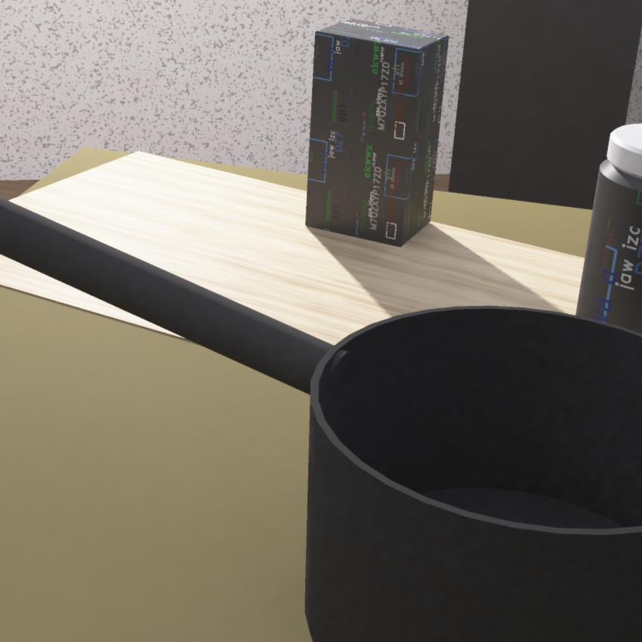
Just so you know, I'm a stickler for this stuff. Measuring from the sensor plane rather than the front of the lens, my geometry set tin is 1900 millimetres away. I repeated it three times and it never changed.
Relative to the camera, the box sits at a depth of 791 millimetres.
